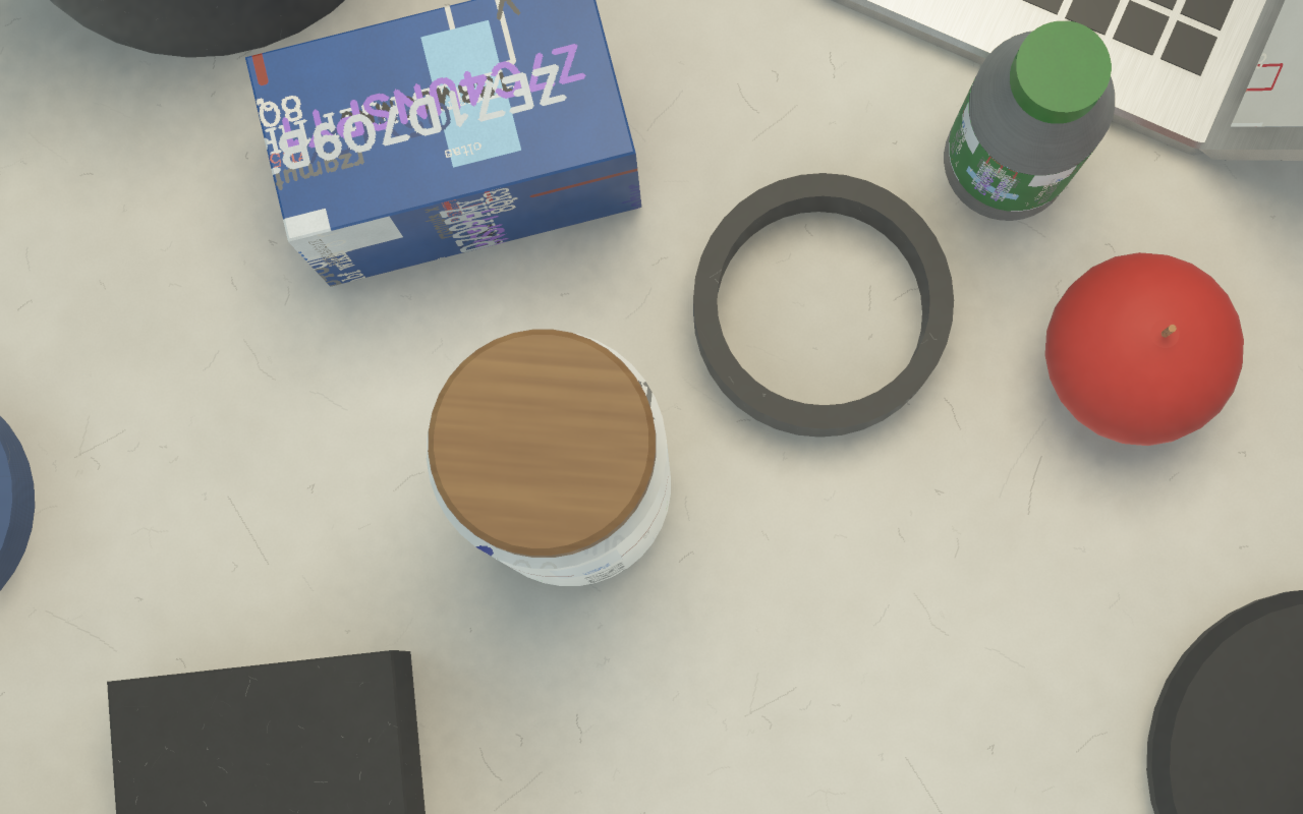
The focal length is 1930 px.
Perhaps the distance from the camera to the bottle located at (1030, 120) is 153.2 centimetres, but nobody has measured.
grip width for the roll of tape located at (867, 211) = 9.2 centimetres
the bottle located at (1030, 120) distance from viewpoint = 62.4 centimetres
